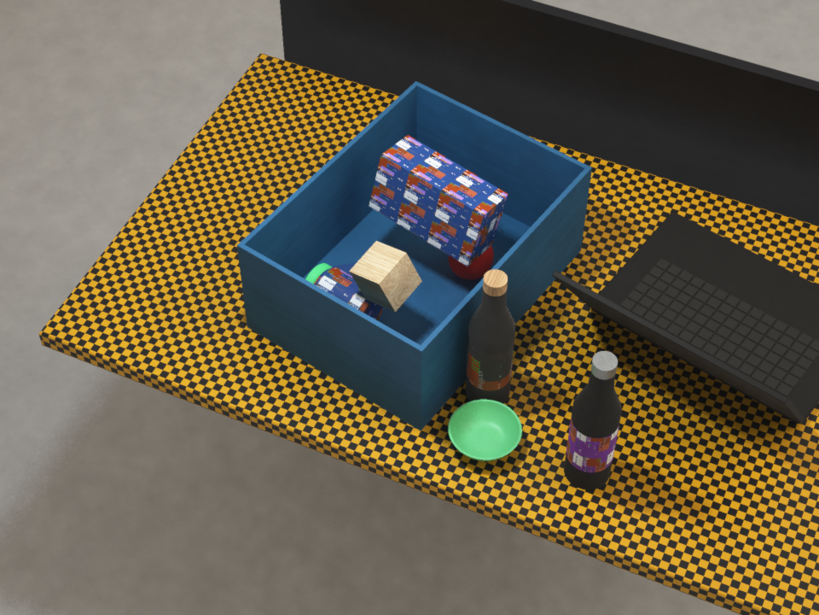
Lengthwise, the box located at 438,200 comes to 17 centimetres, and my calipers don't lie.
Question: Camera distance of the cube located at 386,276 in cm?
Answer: 180

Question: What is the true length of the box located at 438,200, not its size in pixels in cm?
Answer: 17

